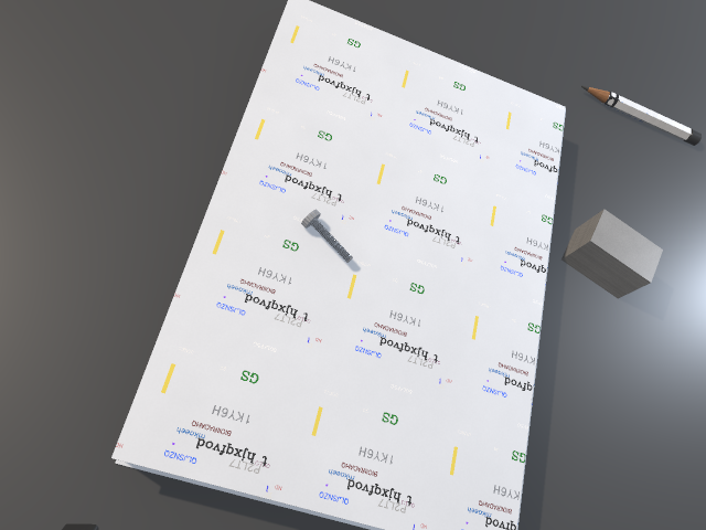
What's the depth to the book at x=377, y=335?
It's 286 millimeters away.
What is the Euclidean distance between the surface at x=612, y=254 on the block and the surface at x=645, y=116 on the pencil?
They're about 128 millimeters apart.
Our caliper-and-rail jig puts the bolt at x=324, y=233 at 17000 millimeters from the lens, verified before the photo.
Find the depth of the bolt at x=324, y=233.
About 290 millimeters, going by the photo. Is 17000 millimeters a typo?
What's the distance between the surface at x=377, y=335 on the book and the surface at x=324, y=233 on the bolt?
It's about 51 millimeters.
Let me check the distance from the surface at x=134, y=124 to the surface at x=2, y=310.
I get 106 millimeters.
